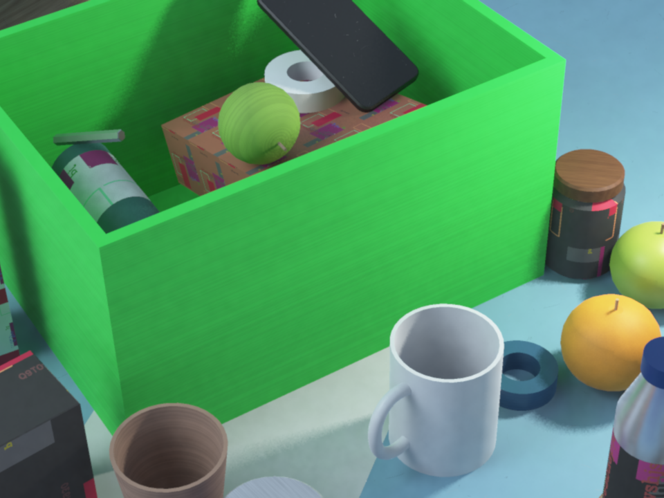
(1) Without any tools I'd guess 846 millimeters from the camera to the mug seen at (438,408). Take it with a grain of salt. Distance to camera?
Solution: Looks like 1041 millimeters.
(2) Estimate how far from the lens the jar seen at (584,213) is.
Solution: 1191 millimeters.
